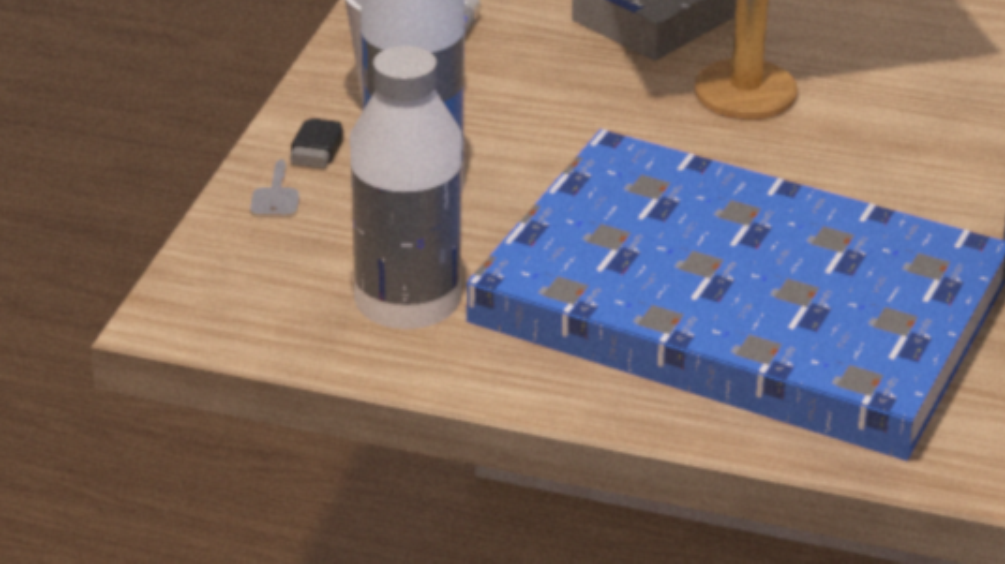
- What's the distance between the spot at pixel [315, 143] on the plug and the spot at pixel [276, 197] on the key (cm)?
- Approximately 4.6 cm.
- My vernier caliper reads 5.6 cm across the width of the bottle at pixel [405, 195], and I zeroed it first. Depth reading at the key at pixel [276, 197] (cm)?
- Approximately 137.2 cm.
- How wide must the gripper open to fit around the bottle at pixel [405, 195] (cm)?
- 5.6 cm.
